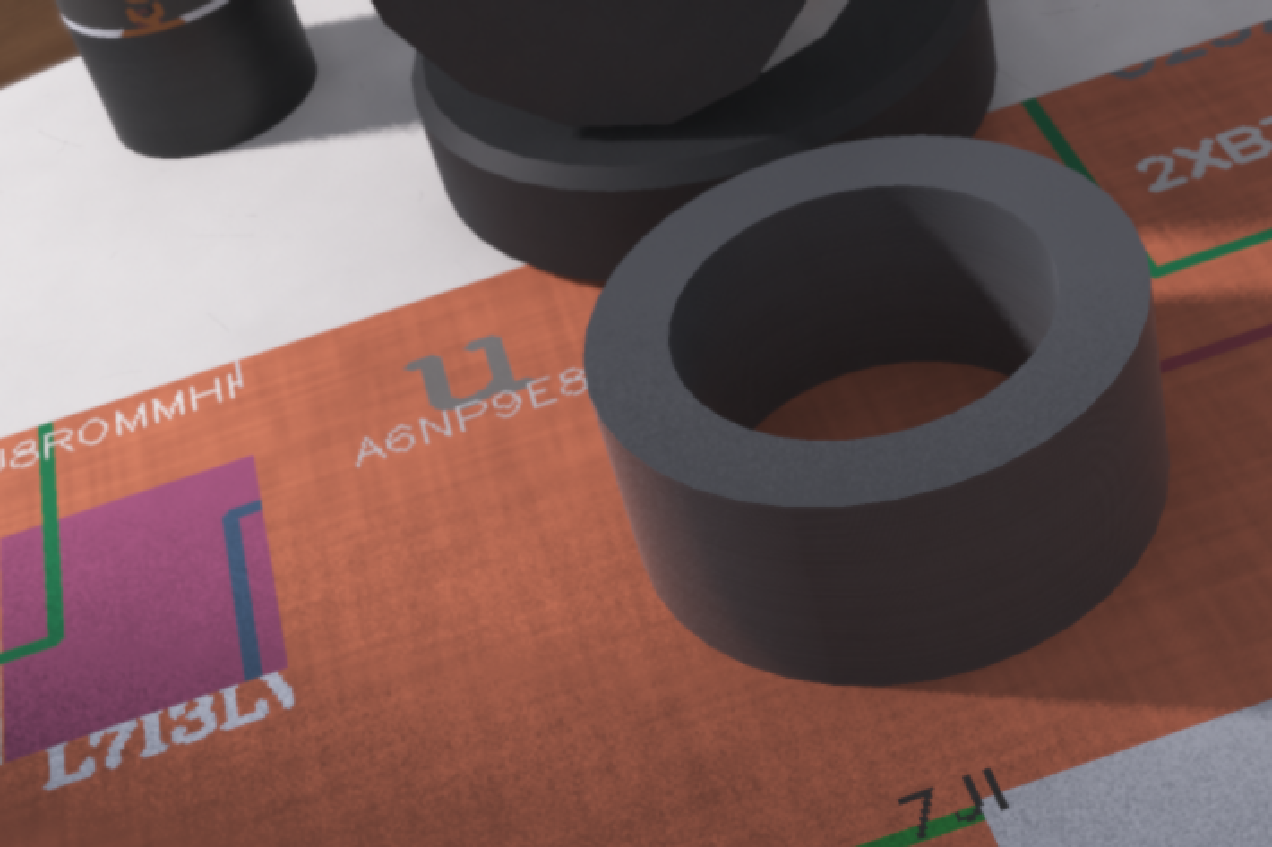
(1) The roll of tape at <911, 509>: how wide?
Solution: 104 millimetres
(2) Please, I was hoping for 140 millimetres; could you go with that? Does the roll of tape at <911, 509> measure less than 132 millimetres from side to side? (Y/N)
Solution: Y
